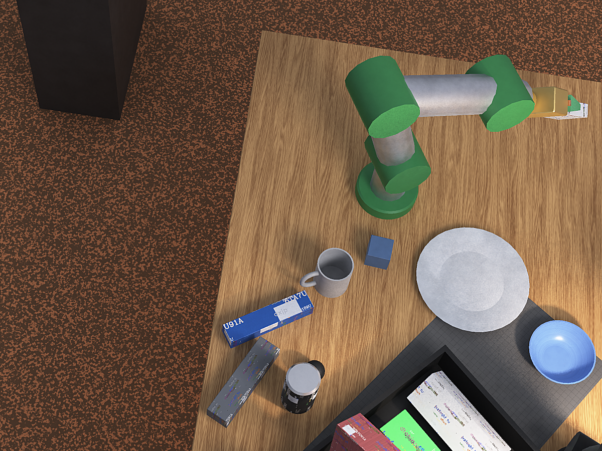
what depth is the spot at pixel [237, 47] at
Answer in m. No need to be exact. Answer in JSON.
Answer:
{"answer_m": 3.4}
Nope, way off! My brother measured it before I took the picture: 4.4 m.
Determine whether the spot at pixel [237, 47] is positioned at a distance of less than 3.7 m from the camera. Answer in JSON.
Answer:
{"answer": false}
